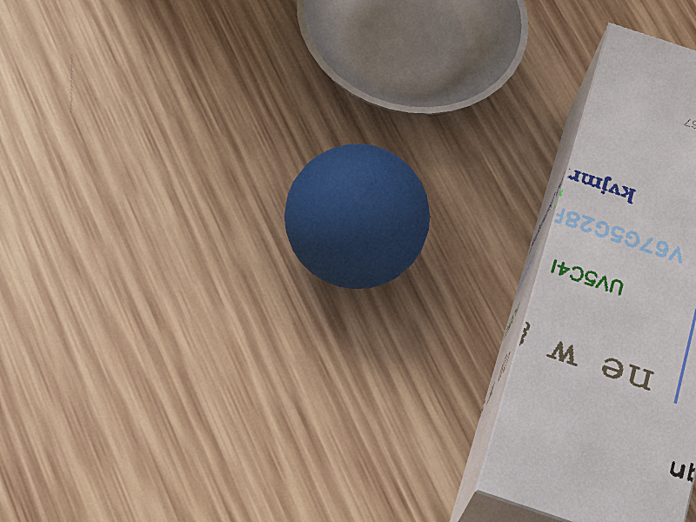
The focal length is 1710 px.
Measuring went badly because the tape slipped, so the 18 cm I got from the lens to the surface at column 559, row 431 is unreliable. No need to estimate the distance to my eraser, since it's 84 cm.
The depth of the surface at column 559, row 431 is 59 cm.
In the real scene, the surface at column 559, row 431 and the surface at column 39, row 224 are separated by 23 cm, point to point.
